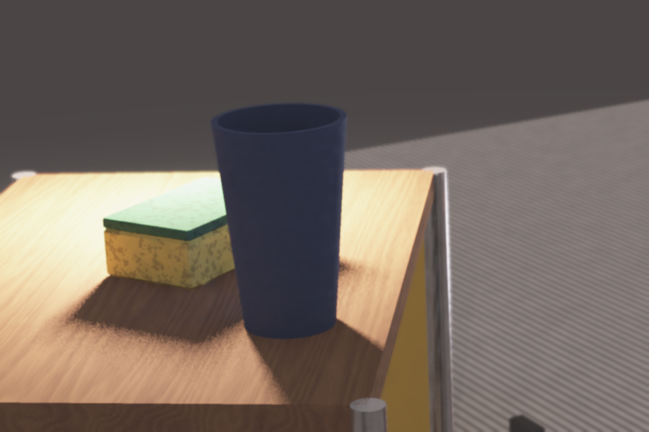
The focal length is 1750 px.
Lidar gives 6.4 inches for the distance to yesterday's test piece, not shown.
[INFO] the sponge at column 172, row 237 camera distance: 37 inches
